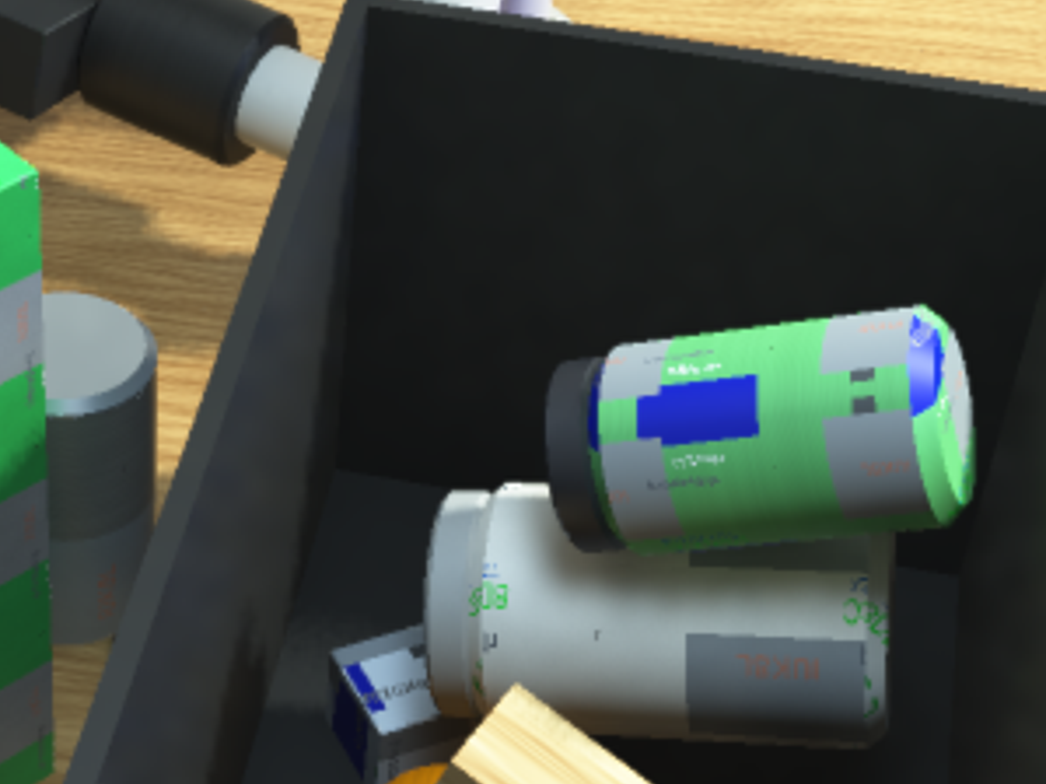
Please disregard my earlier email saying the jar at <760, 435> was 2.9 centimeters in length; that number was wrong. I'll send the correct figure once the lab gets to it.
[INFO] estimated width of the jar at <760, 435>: 6.5 centimeters.
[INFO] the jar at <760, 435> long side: 12.9 centimeters.
